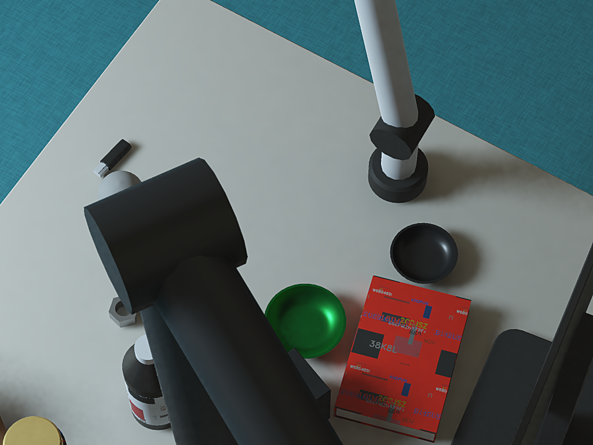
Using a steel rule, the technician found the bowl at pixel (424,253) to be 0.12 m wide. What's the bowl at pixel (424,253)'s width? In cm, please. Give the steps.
Real span: about 12.0 cm (as stated)
There's nothing to calculate: the width is 12.0 cm.
